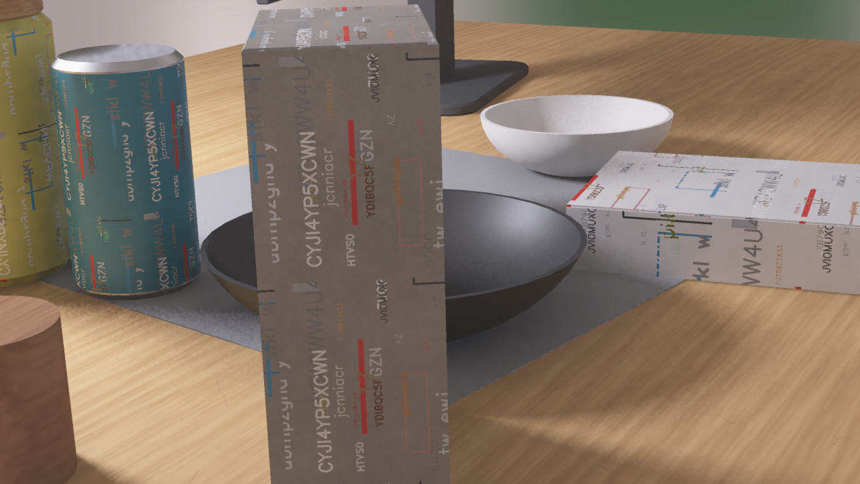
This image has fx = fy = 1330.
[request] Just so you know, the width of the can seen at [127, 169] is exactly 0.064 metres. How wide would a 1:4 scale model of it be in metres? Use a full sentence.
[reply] It works out to 0.016 metres.
